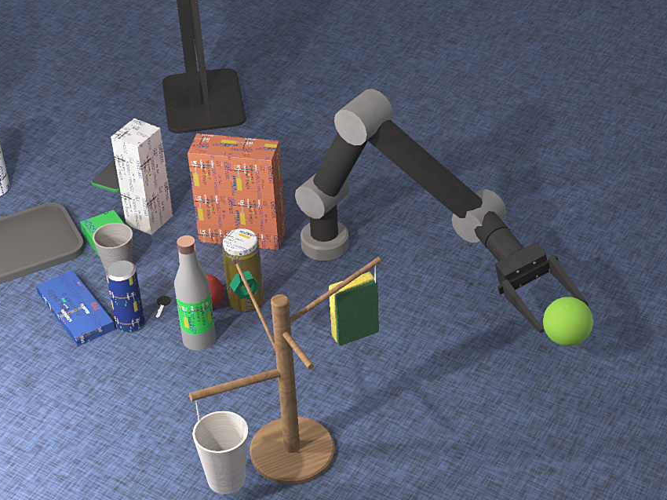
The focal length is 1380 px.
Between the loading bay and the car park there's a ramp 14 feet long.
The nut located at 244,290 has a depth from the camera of 7.4 feet.
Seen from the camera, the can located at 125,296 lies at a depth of 8 feet.
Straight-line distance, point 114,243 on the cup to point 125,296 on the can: 0.7 feet.
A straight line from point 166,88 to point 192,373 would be 2.9 feet long.
